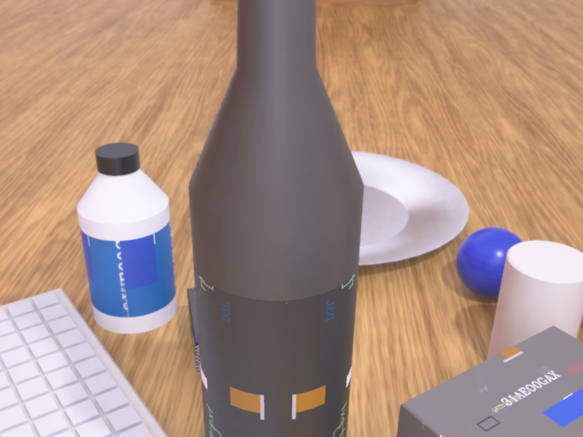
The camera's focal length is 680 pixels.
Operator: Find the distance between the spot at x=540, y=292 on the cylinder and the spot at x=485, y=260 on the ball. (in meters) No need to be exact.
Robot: approximately 0.1 metres
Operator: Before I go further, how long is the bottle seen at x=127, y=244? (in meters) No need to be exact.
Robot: approximately 0.14 metres
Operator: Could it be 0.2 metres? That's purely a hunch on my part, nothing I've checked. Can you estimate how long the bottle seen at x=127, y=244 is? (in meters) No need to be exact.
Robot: approximately 0.14 metres
